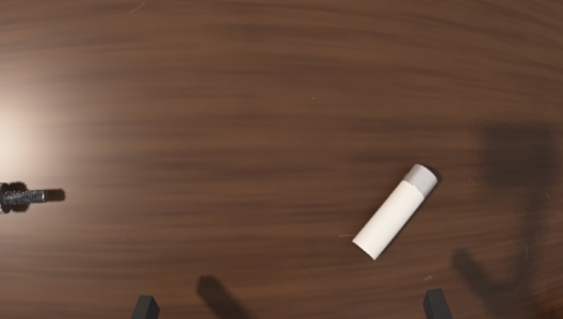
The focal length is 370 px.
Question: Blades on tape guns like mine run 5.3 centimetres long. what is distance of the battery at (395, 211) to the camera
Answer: Approximately 16.7 centimetres

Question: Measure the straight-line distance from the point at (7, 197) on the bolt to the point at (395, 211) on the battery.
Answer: Approximately 18.1 centimetres

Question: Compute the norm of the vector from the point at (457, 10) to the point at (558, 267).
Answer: Approximately 19 centimetres

